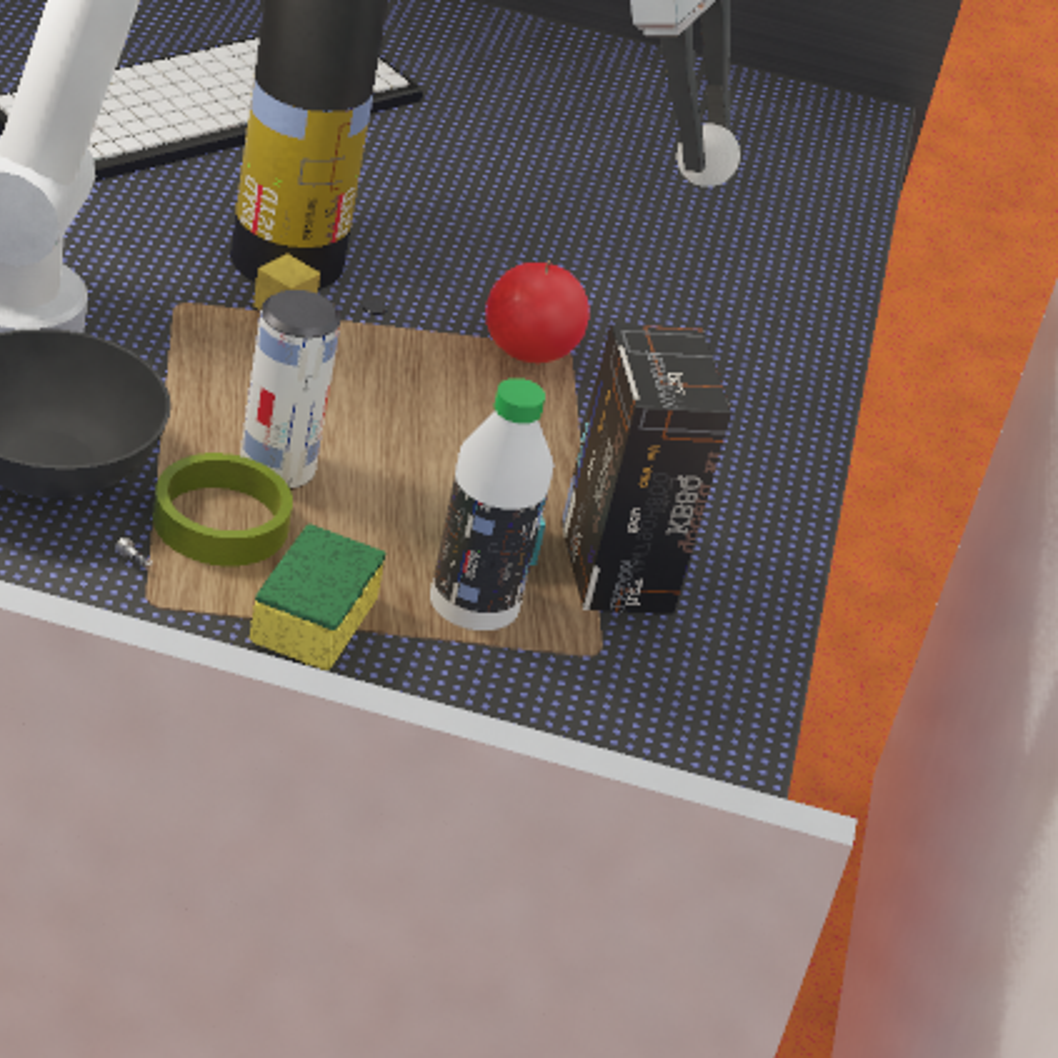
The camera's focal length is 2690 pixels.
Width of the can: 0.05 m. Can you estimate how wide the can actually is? 0.05 m
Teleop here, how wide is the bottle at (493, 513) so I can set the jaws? 0.06 m
